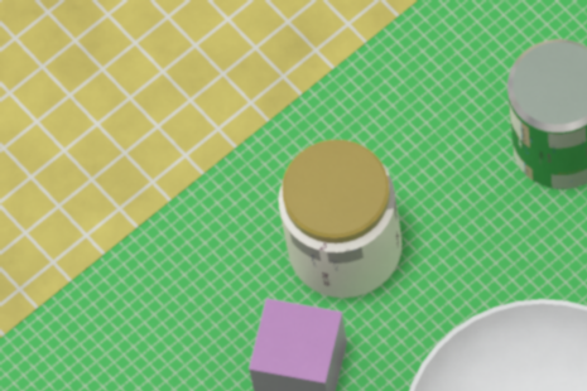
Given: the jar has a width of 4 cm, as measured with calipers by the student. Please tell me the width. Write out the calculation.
Actual size: about 4.0 cm (your figure)
Answer: 4.0 cm
